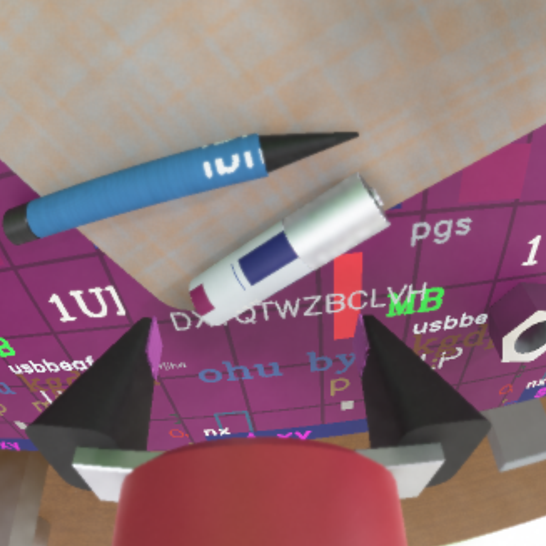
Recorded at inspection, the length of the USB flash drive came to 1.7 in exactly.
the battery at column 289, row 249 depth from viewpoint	4.9 in
